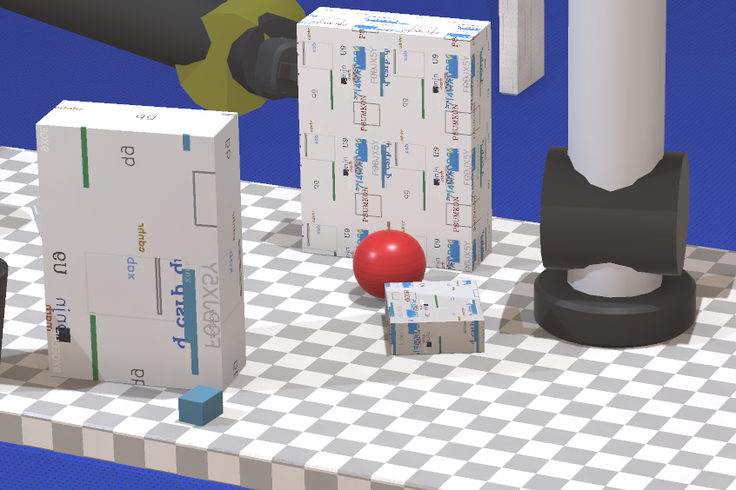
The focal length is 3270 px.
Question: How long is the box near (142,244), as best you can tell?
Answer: 0.7 feet.

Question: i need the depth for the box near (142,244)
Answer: 8.5 feet.

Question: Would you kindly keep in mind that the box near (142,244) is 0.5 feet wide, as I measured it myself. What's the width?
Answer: 0.5 feet.

